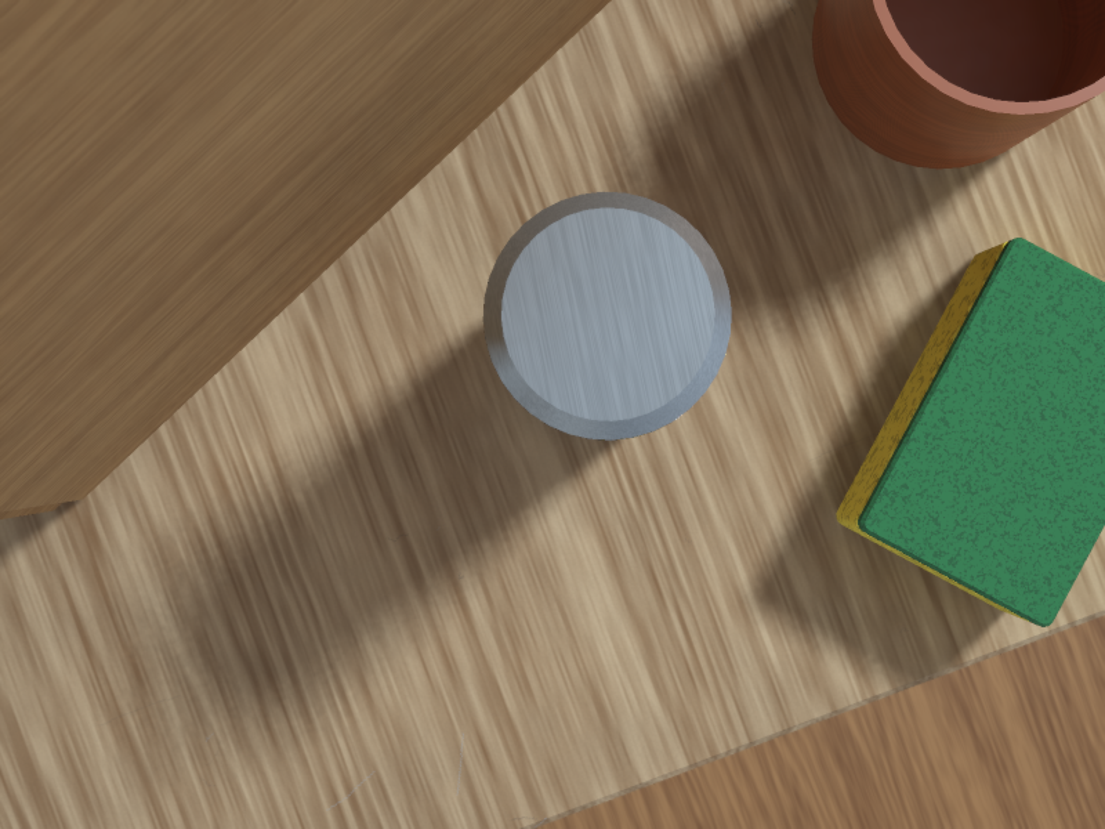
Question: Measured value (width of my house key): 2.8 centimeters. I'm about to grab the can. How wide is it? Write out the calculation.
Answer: Depth ≈ 32.4 cm
Endpoints: (484, 316), (731, 316)
Size in the image = 731 − 484 = 247 px
Focal length ≈ 1530 px
Physical size = depth × size in the image / focal length = 32.4 × 247 / 1530 = 5.2 cm
